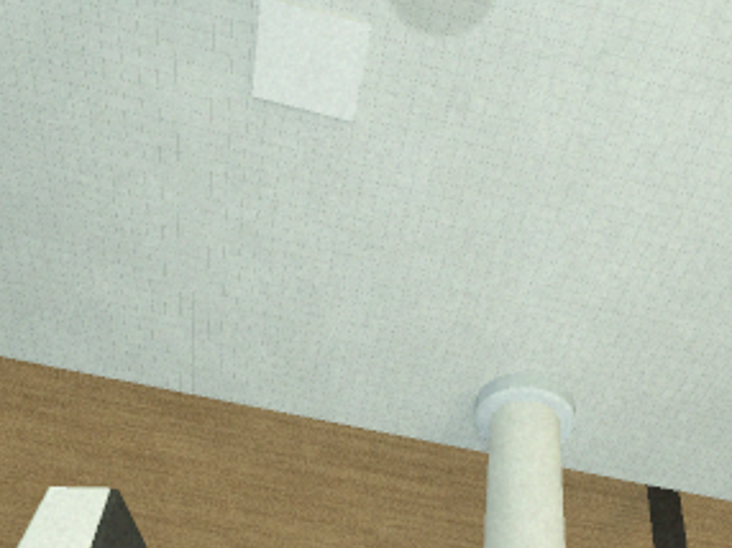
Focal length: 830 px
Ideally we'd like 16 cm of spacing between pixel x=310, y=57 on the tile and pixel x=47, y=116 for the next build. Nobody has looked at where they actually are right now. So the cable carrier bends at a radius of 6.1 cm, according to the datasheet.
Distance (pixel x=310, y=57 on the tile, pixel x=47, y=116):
20 cm
